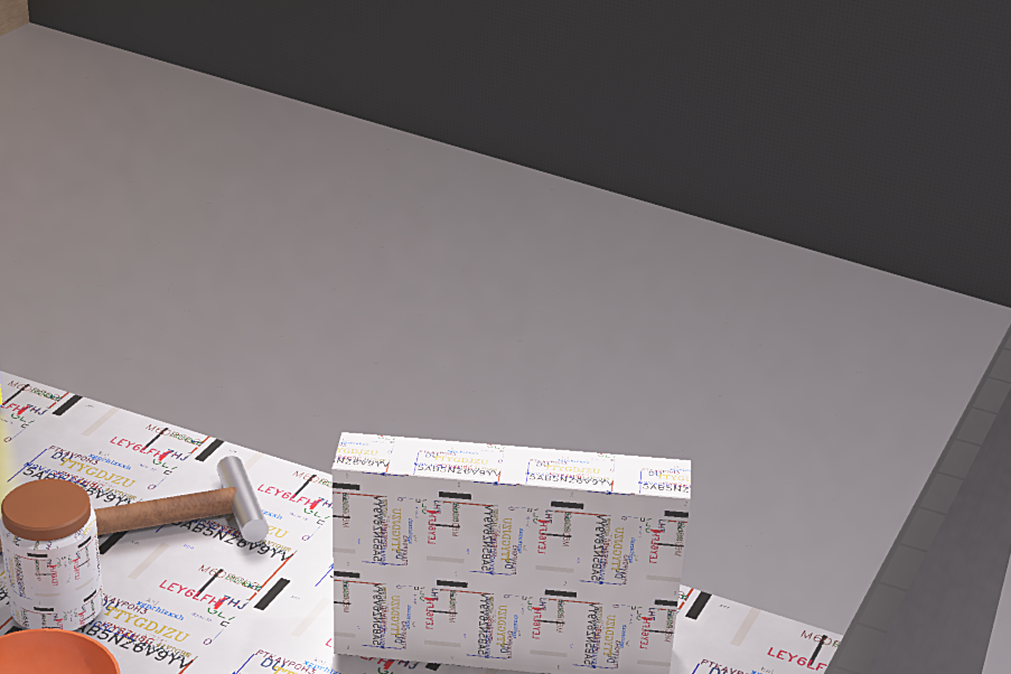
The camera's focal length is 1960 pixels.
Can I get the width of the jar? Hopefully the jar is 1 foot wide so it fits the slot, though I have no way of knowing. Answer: Approximately 0.3 feet
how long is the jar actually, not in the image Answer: Approximately 0.4 feet
